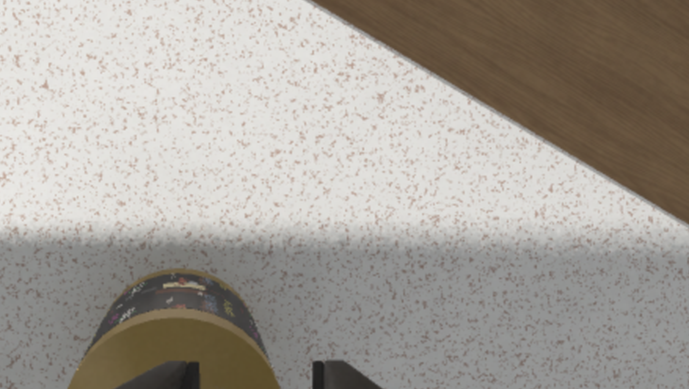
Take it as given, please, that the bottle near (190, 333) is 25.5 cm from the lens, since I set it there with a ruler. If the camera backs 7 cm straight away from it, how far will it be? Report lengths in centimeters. 32.5 cm
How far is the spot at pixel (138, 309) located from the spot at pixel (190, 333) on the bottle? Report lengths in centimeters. 3.6 cm
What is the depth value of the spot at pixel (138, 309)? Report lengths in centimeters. 28.2 cm
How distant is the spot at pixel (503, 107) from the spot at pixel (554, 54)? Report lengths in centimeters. 13.4 cm
